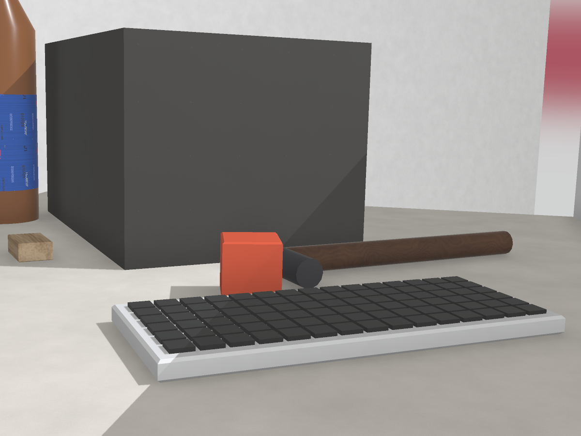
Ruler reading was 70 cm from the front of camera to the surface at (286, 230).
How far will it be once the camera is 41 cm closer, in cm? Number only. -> 29
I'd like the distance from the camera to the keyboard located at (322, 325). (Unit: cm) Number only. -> 45.3
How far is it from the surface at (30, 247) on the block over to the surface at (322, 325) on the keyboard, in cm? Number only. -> 31
